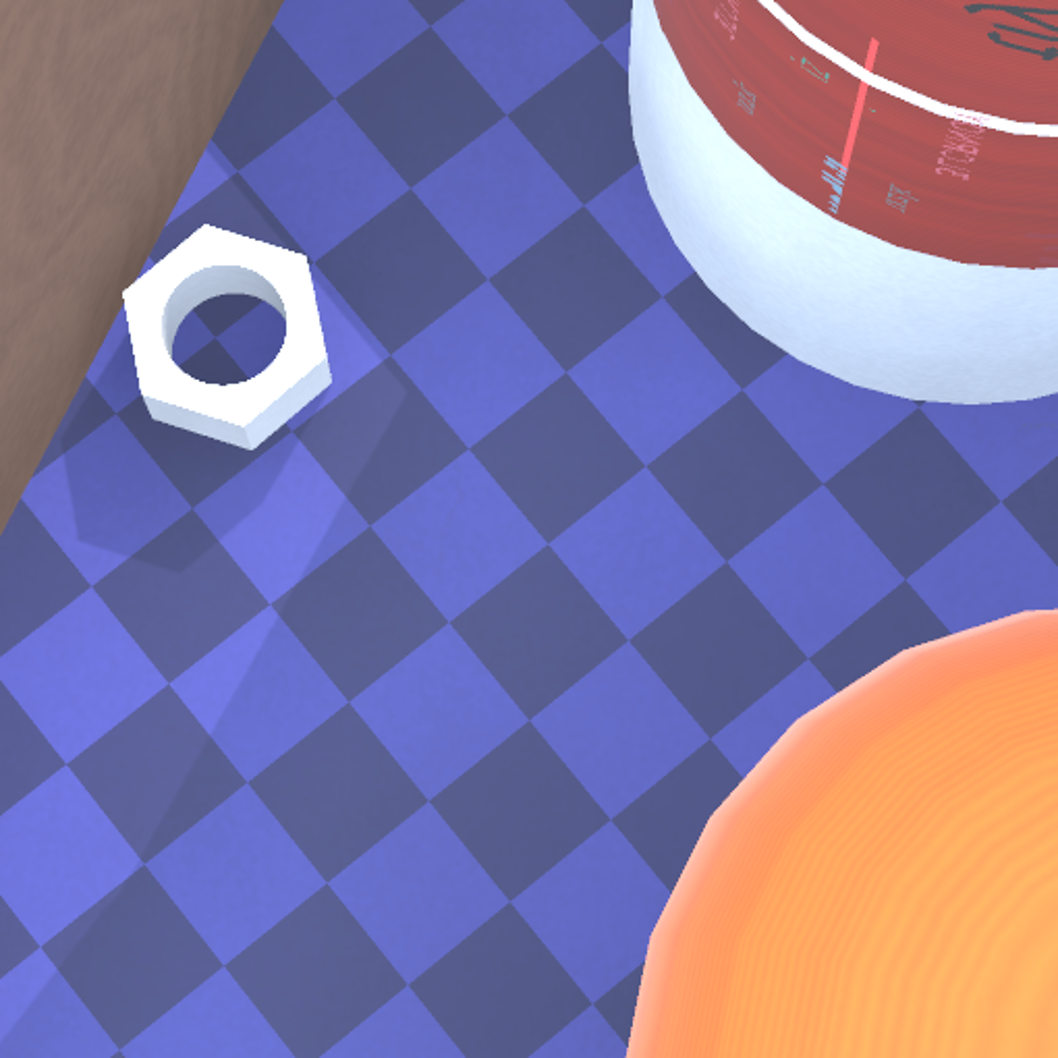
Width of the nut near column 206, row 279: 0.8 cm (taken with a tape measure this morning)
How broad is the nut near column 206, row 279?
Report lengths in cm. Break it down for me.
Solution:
True span ~ 0.8 cm (from the question)
Answer: 0.8 cm
